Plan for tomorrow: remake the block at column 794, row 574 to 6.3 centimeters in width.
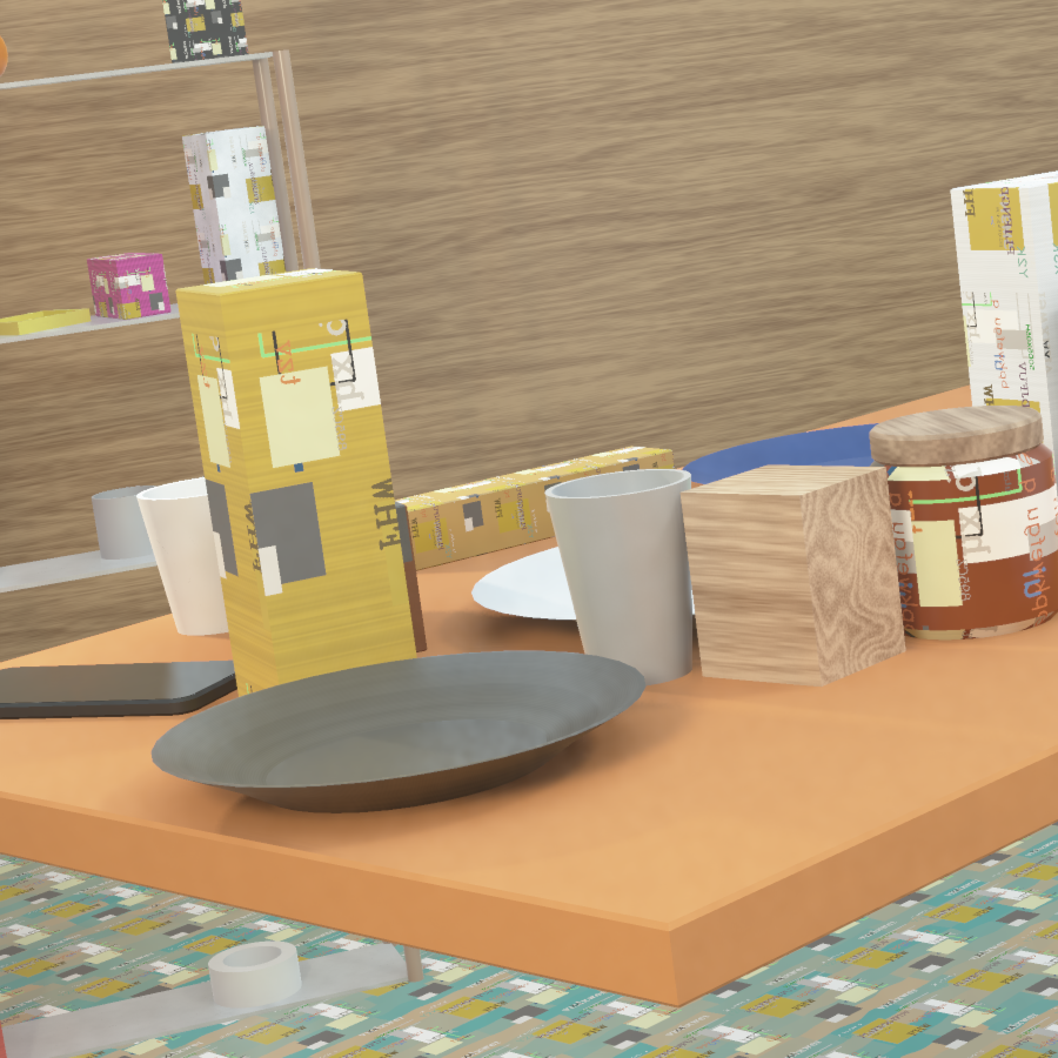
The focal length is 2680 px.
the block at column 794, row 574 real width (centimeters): 9.3
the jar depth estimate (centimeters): 121.7
